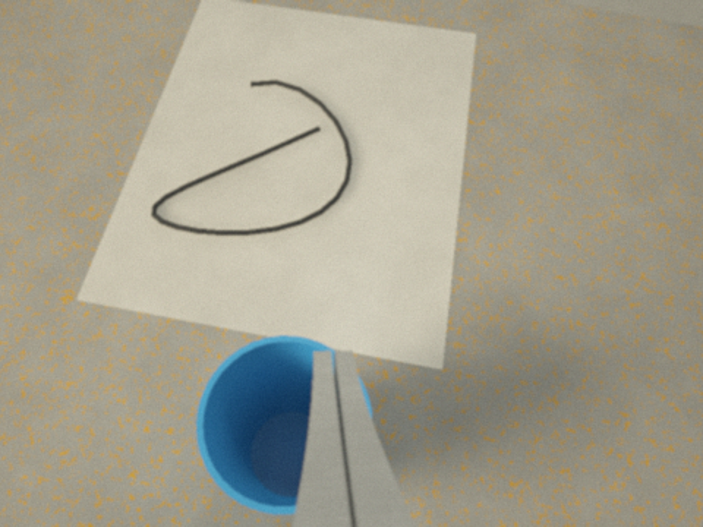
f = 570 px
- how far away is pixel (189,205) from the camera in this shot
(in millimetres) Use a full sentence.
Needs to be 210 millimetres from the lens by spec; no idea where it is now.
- Measured from the camera, pixel (189,205) is 421 millimetres away.
